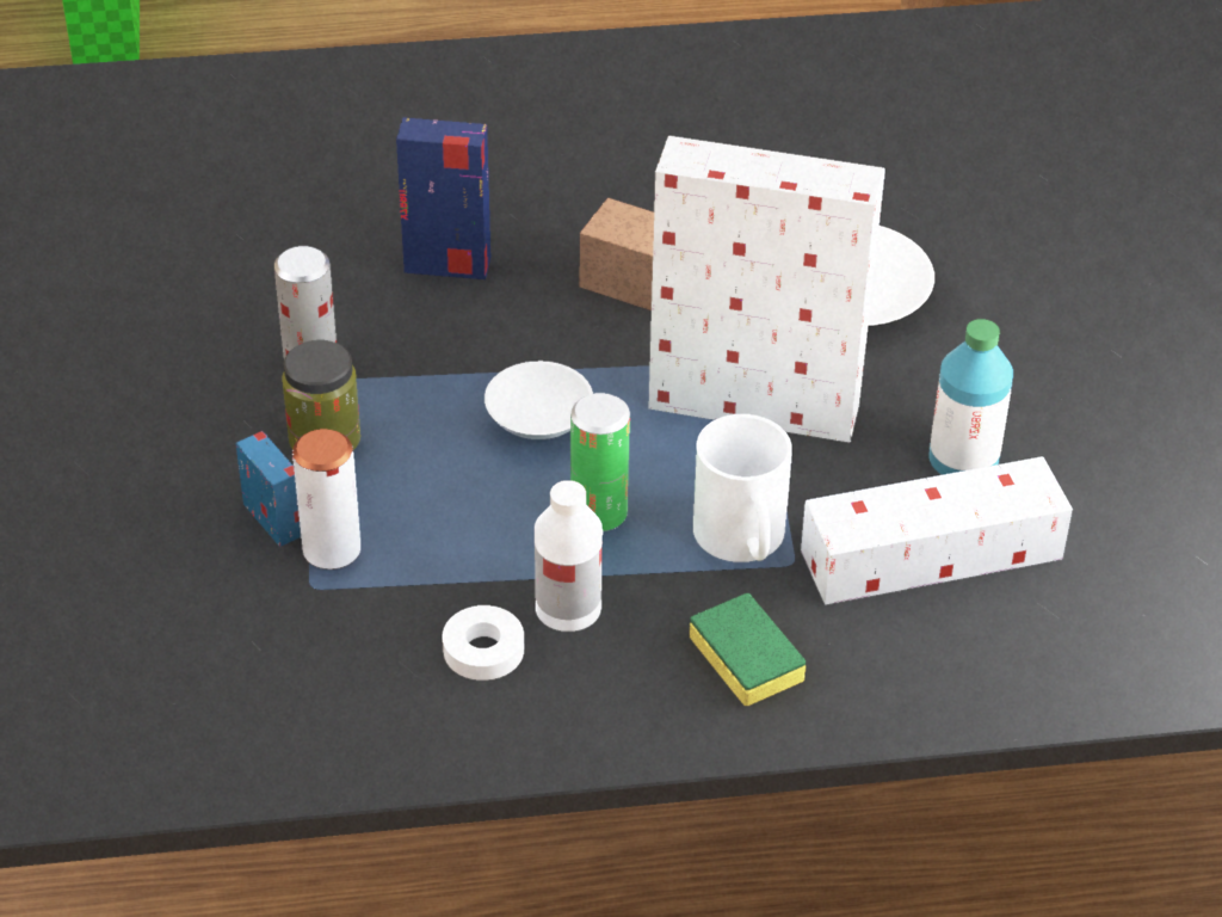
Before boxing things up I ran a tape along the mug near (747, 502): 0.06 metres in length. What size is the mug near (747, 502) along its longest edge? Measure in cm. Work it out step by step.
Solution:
Actual size ≈ 6.0 cm (as stated)
So the length is 6.0 cm.
